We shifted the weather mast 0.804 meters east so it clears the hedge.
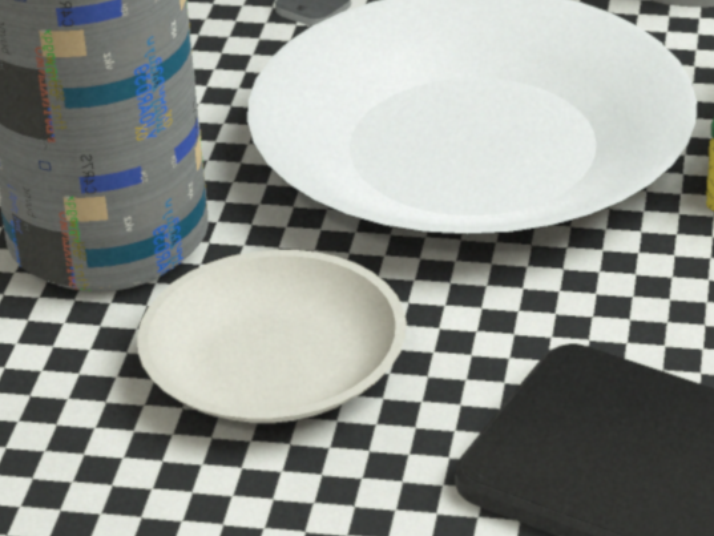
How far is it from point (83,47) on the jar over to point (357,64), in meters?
0.154 meters or so.
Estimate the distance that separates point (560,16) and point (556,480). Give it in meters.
0.224 meters or so.
